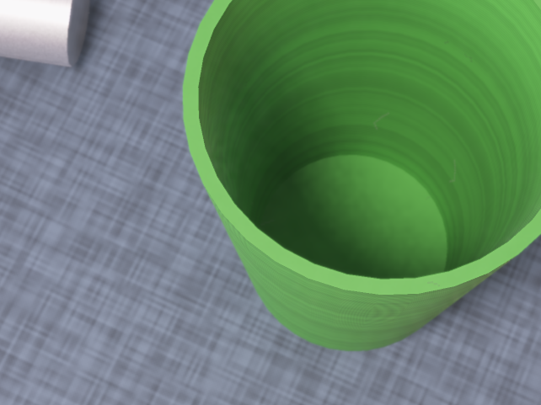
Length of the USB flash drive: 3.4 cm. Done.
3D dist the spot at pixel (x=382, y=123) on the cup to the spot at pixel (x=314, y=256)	3.9 cm
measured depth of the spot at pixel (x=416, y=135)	35.4 cm
